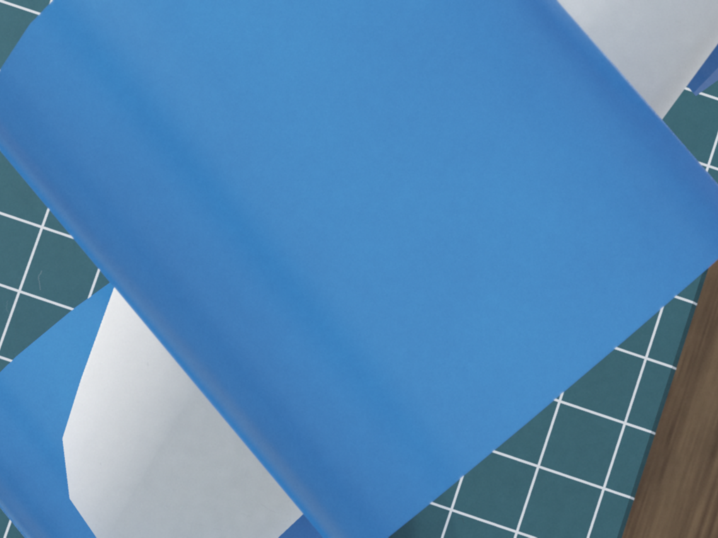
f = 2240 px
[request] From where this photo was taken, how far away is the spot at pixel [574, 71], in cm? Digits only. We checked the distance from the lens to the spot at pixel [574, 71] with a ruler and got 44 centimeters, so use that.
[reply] 44
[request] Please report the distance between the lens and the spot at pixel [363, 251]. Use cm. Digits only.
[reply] 41.8
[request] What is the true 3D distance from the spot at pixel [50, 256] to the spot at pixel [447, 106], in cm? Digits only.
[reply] 62
